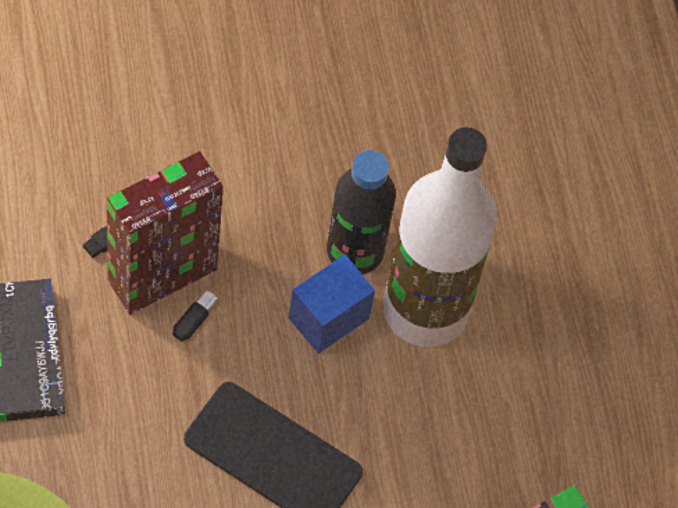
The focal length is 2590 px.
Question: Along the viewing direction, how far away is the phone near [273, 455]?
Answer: ~219 centimeters

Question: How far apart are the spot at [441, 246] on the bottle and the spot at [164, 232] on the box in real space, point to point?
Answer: ~23 centimeters

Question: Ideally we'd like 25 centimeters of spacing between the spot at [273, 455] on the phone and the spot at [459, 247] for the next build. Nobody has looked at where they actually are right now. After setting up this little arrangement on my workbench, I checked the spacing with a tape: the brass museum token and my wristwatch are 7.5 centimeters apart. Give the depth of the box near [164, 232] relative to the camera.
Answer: ~214 centimeters

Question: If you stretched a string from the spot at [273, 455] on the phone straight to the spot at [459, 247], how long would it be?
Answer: ~26 centimeters

